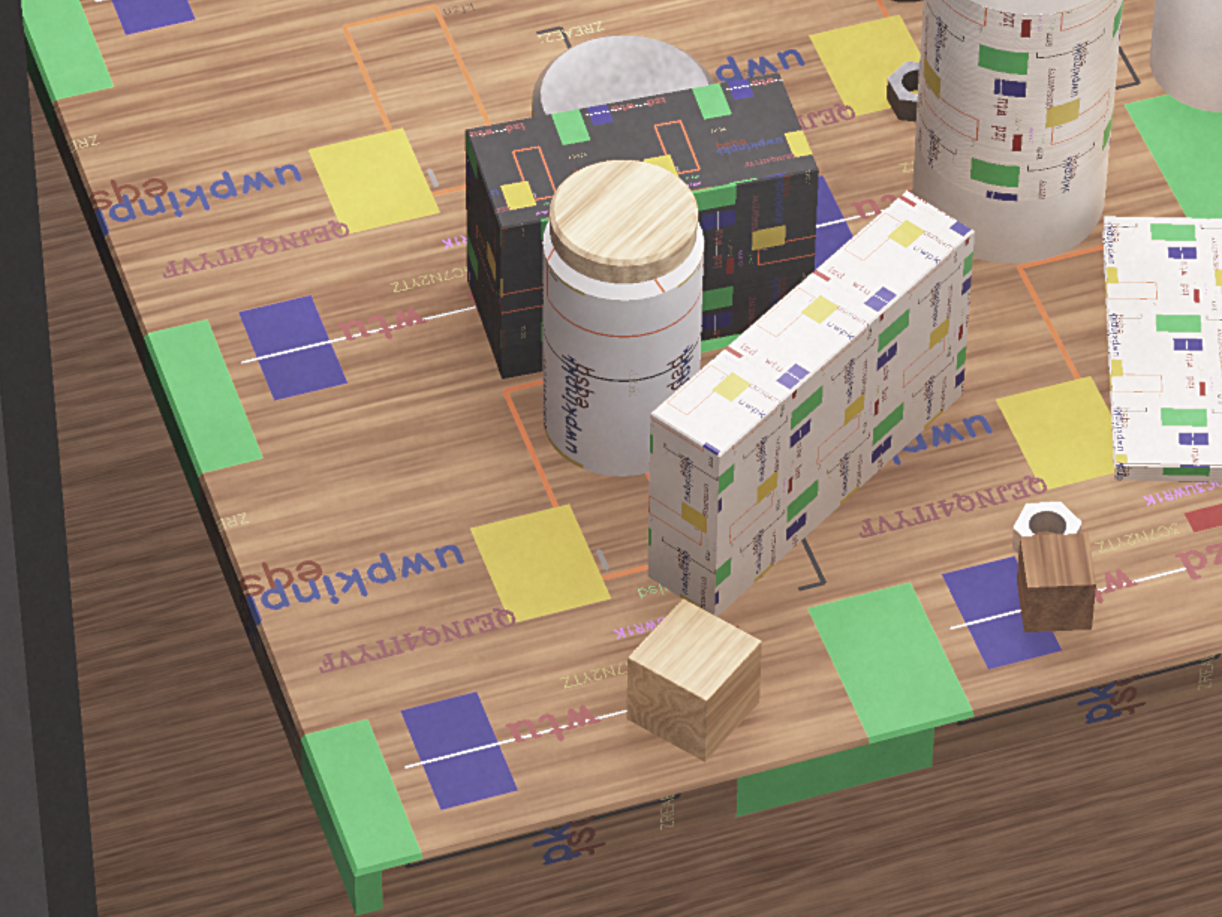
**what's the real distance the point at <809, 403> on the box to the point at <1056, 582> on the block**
about 0.13 m

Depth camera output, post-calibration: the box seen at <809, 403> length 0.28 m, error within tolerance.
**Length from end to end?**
0.28 m

